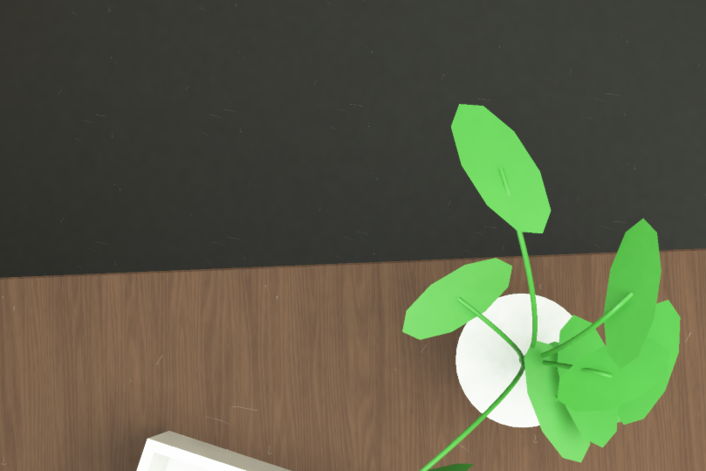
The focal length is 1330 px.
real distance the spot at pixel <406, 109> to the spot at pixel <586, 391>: 1.11 metres.
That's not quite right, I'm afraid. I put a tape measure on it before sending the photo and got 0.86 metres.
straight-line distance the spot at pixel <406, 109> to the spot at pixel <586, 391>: 0.86 metres.
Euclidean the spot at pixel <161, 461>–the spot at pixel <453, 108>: 0.745 metres.
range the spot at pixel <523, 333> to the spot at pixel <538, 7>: 0.761 metres.
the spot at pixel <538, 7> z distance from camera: 1.597 metres.
